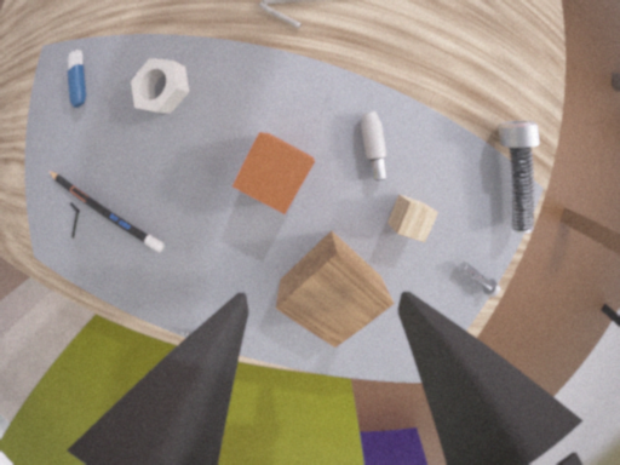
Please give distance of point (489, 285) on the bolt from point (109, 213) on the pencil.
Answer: 31.3 cm.
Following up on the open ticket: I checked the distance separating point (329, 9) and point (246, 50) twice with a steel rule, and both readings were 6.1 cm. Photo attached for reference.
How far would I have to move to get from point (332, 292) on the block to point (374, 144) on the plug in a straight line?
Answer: 9.1 cm.
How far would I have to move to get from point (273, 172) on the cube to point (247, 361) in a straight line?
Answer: 19.1 cm.
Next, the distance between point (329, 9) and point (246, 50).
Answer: 6.1 cm.
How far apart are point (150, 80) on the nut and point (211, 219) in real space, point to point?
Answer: 10.8 cm.
